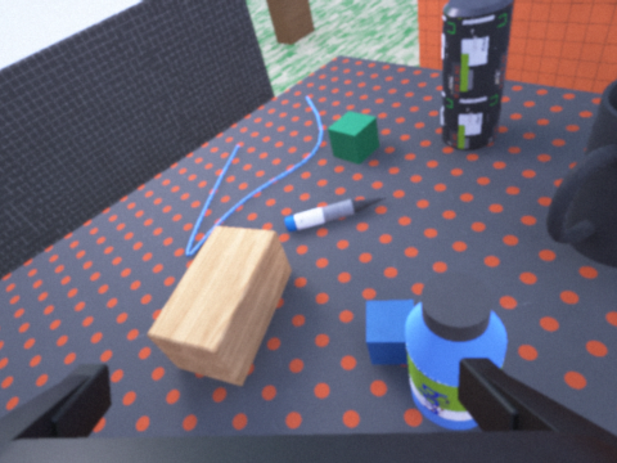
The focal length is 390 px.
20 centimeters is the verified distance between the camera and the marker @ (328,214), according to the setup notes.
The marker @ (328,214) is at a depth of 20 centimeters.
